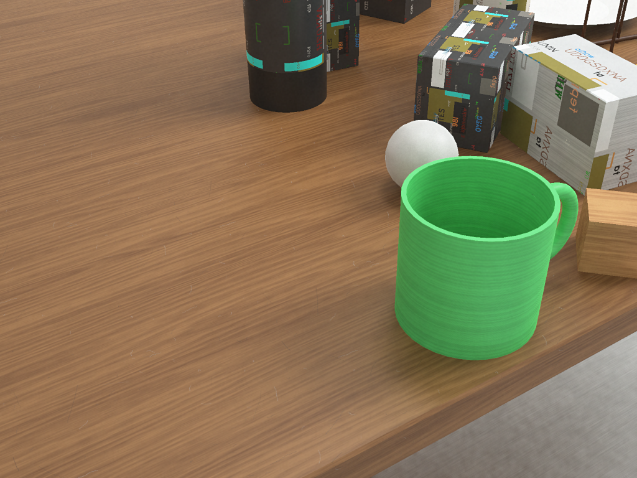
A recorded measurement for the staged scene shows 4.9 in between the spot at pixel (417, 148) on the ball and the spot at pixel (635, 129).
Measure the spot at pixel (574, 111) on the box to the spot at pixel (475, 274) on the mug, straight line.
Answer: 6.7 in
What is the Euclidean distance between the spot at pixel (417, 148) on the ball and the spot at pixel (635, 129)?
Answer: 4.9 in
